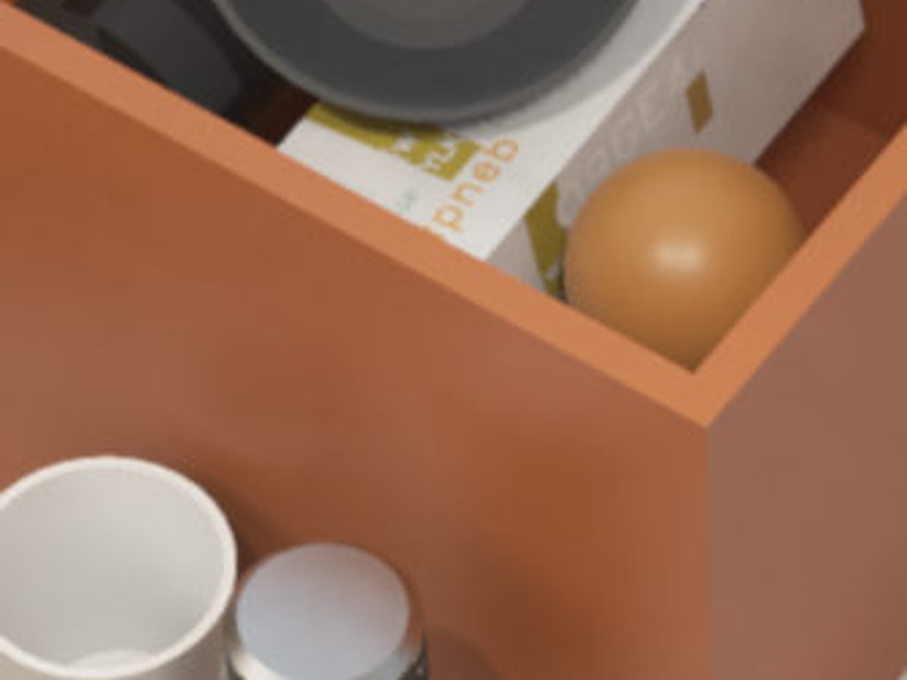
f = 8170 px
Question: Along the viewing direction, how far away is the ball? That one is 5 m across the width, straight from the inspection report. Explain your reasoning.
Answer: 5 m can't be right, so I'll go by the picture.
Actual span ~ 5.3 cm
Opposite edges: (601, 185), (748, 308)
Span in pixels = sqrt((748 - 601)**2 + (308 - 185)**2) = 192 px
Distance = focal length * actual span / span in pixels = 8170 * 5.3 / 192 = 225.5 cm
